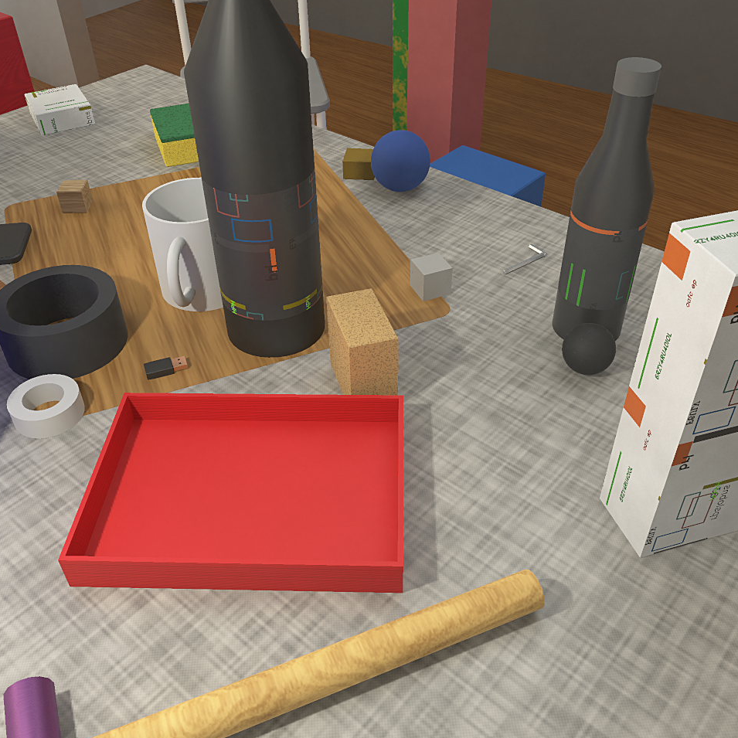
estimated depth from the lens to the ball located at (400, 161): 0.862 m.
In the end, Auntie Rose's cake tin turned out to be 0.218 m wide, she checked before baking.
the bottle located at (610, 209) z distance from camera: 0.604 m.
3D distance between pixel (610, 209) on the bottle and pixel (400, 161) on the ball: 0.315 m.
